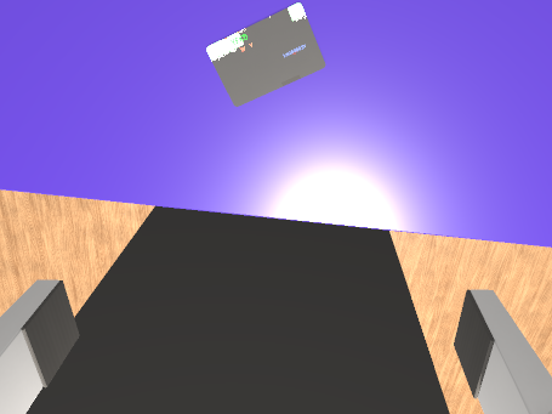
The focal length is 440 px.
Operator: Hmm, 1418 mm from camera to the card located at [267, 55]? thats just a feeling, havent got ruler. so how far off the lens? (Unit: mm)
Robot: 364 mm
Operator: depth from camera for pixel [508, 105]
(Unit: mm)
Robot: 367 mm
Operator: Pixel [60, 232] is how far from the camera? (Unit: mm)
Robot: 1521 mm
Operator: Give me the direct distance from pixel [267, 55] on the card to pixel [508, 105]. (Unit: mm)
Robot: 210 mm
